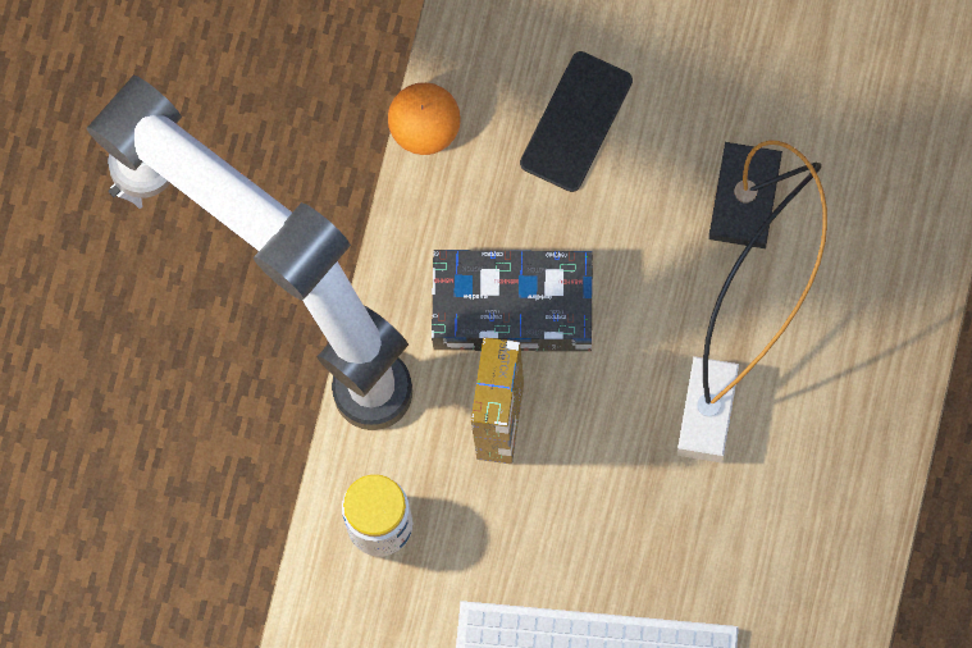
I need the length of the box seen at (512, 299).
About 0.17 m.

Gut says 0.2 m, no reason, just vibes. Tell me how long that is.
About 0.17 m.

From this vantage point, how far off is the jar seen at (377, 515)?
About 4.39 m.

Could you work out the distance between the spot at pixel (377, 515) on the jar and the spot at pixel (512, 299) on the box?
About 0.29 m.

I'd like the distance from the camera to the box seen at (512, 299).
About 4.5 m.

